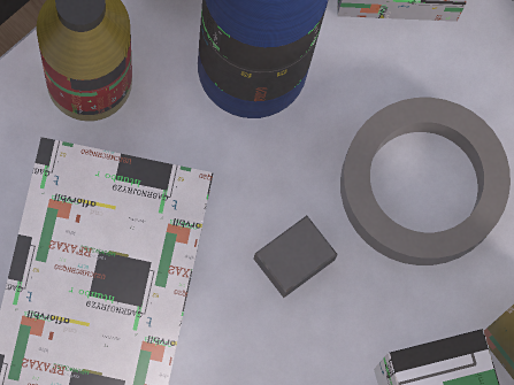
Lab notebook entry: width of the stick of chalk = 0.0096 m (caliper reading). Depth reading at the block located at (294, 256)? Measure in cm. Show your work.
Actual span ≈ 4.5 cm
Edge pixels: (268, 276), (322, 236)
Apparent span = √((322 - 268)² + (276 - 236)²) = 67 px
Focal length ≈ 1750 px
Distance = focal length · actual span / apparent span = 1750 · 4.5 / 67 = 117.5 cm
